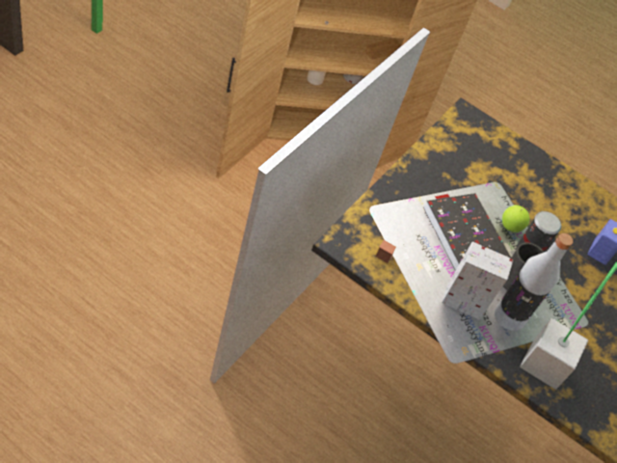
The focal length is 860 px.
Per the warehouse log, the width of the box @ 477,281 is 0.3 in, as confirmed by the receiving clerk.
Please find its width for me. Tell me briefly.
That 0.3 in doesn't fit this picture. I'd estimate 0.3 feet.

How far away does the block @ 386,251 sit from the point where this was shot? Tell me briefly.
The block @ 386,251 sits about 6.5 feet away.

